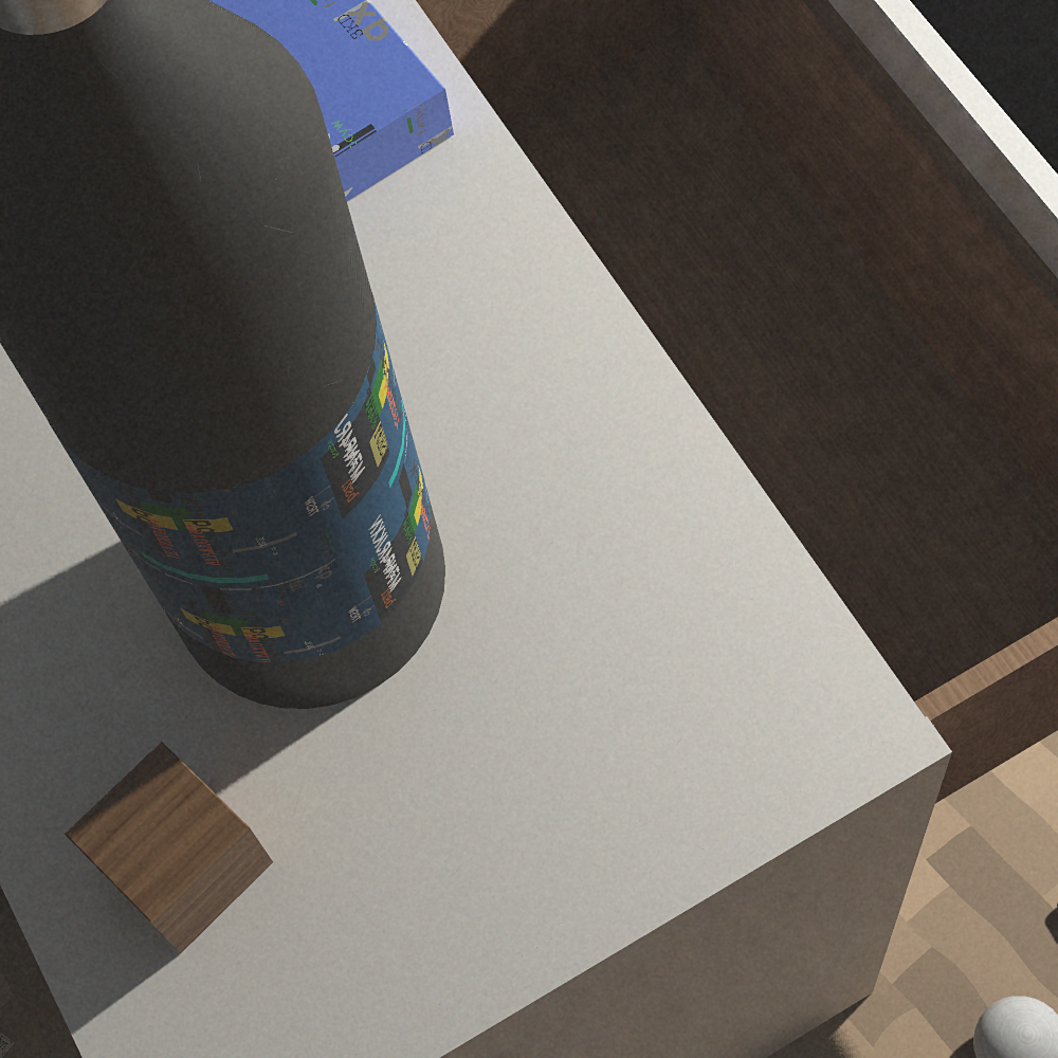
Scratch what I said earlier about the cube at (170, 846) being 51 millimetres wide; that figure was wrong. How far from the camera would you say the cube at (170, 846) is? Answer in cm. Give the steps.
Actual span ~ 5.0 cm
Endpoints: (114, 787), (229, 904)
Apparent span = sqrt((229 - 114)**2 + (904 - 787)**2) = 164 px
Focal length ~ 2100 px
Distance from the camera = focal length * actual span / apparent span = 2100 * 5.0 / 164 = 64.0 cm
